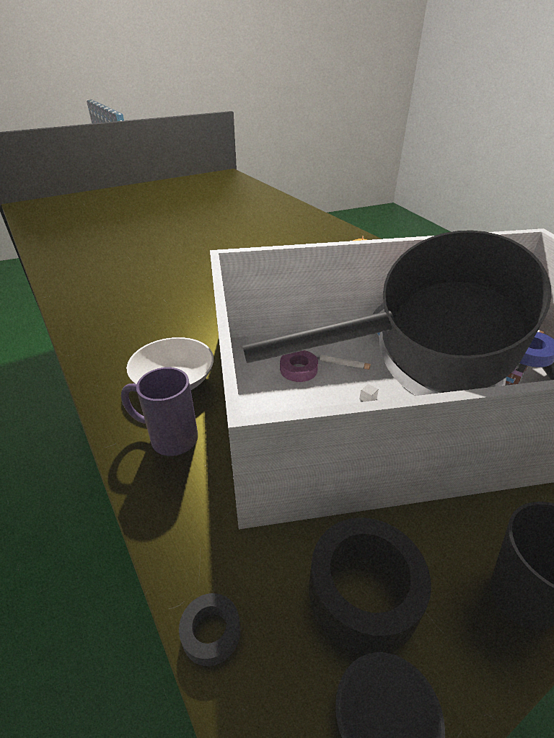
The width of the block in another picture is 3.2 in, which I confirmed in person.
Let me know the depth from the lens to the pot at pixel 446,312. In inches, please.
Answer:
About 22.1 in.
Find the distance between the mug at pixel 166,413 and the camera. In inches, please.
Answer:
About 20.9 in.
